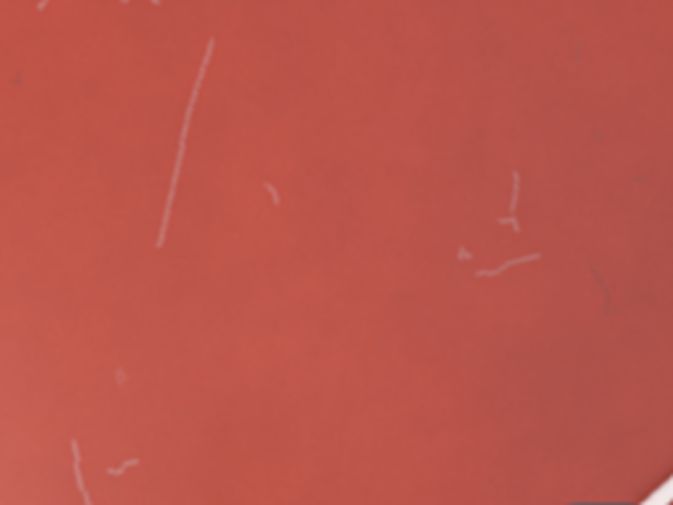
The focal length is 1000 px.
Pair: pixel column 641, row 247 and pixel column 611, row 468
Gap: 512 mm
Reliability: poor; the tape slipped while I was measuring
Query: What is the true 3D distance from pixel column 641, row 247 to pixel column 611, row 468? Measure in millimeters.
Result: 49
